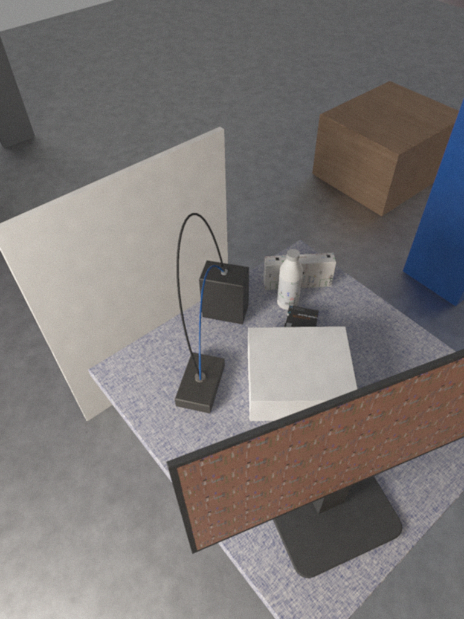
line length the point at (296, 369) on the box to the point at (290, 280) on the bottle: 23.8 centimetres
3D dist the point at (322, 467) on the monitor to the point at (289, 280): 56.4 centimetres
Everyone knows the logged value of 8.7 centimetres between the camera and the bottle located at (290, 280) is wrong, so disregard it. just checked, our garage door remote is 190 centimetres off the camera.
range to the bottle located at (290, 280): 118.6 centimetres
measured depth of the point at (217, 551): 161.1 centimetres
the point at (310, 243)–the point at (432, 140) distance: 82.4 centimetres
